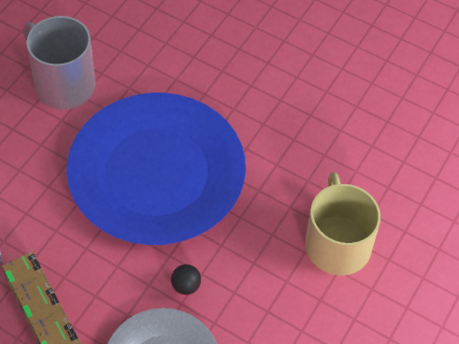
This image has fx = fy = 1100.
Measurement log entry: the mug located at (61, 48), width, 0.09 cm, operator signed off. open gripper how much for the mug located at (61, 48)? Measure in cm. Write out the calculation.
0.09 cm can't be right, so I'll go by the picture.
Distance ~ 157.7 cm
Edge pixels: (31, 69), (92, 56)
Apparent size = sqrt((92 - 31)**2 + (69 - 56)**2) = 62 px
True size = distance * apparent size / focal length = 157.7 * 62 / 1100 = 8.9 cm
